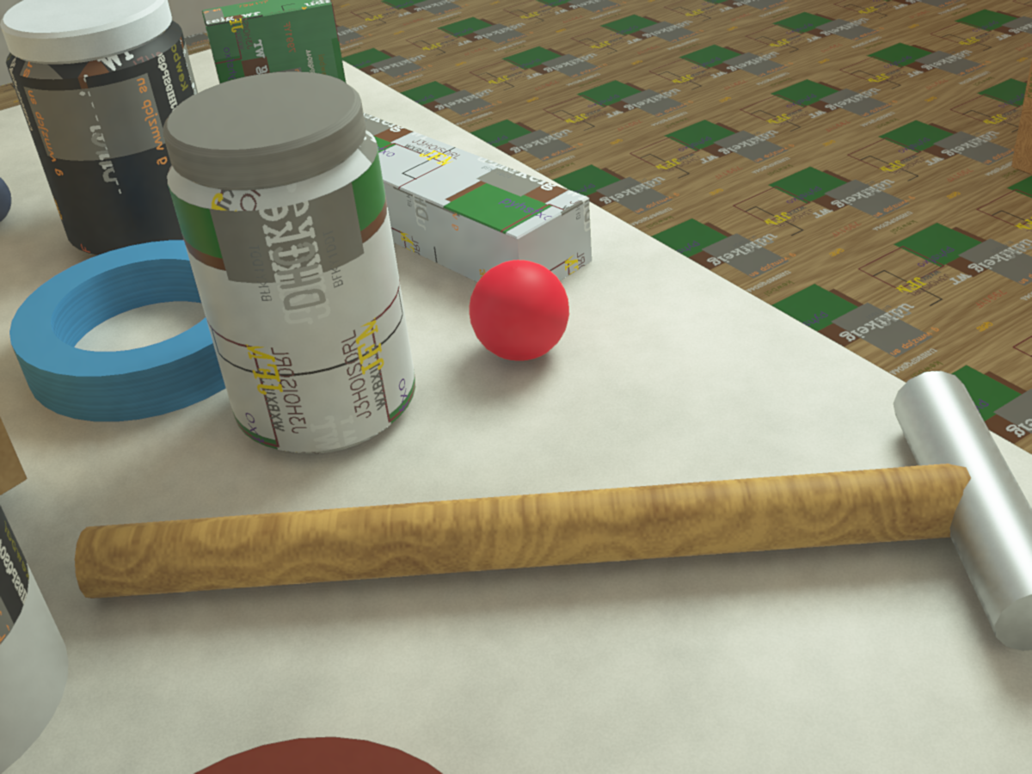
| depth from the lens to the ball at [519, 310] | 476 mm |
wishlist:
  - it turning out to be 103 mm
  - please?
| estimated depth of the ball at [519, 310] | 476 mm |
